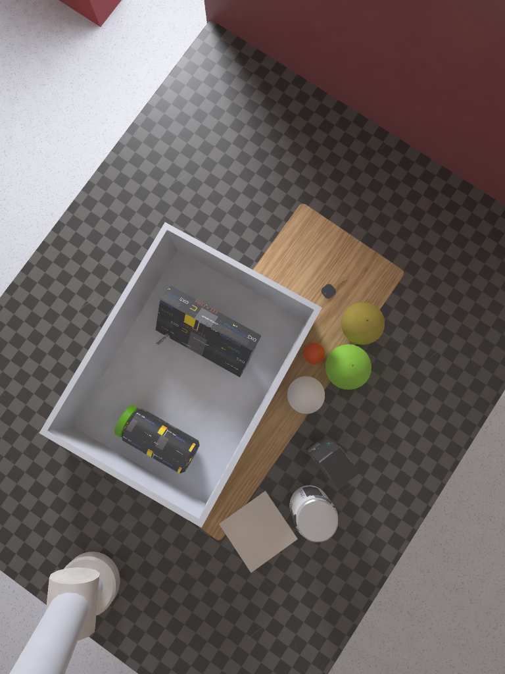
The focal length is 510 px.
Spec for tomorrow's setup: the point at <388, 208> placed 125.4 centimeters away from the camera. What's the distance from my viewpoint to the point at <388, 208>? 98.6 centimeters.
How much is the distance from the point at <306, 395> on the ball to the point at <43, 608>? 136.3 centimeters.
